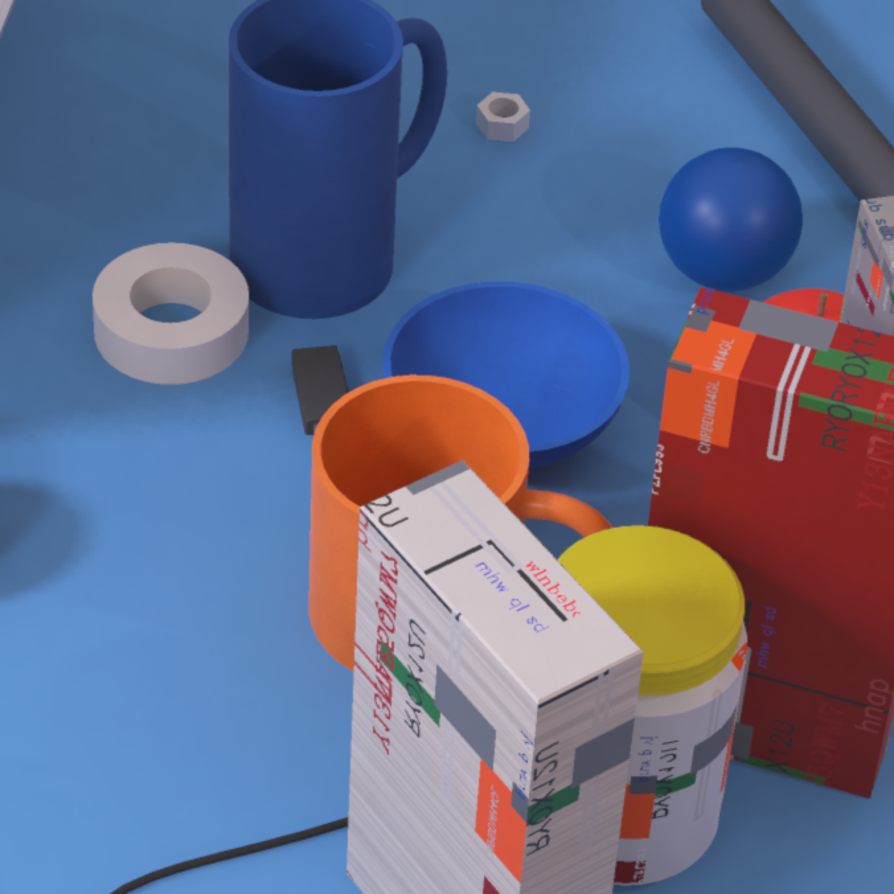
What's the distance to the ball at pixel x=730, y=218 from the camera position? Maybe 130.8 cm.
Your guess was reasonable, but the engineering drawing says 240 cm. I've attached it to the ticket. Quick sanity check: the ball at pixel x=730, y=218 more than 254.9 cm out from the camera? No
